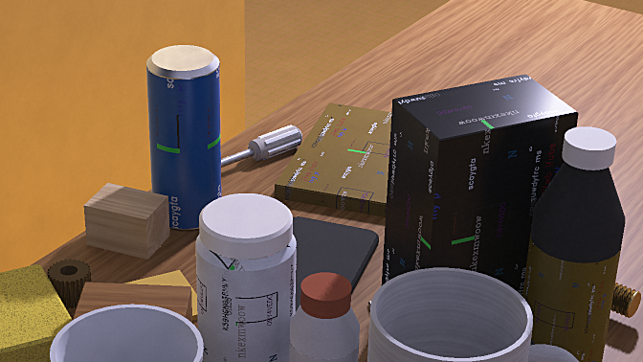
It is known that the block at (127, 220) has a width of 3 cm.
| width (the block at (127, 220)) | 3 cm |
